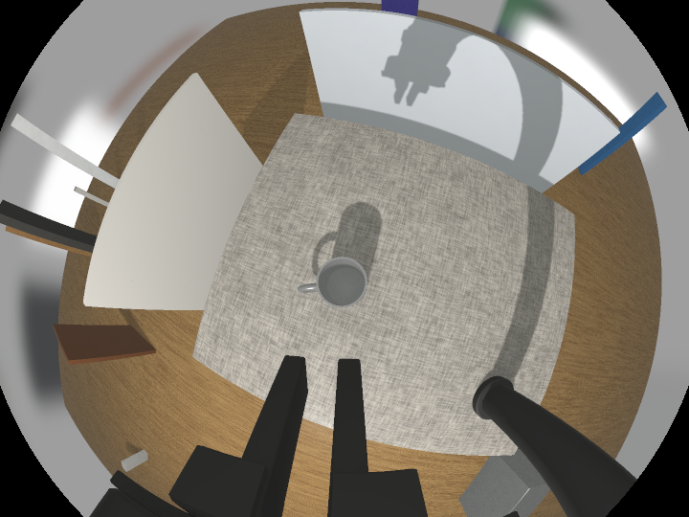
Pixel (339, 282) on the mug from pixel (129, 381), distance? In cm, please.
250.8
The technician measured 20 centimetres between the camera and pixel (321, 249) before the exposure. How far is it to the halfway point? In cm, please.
10
